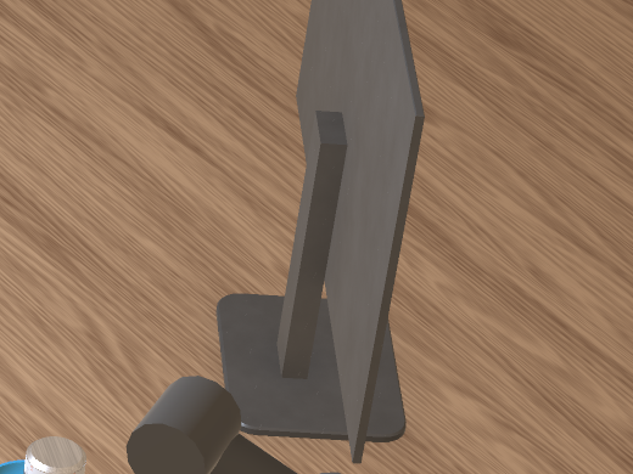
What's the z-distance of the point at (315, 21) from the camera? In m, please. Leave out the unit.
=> 4.17
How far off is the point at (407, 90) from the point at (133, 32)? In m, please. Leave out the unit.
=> 0.98
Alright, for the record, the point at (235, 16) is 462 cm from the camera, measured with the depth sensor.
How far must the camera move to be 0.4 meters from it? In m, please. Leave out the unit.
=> 4.22
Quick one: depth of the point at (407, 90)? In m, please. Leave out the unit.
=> 3.63
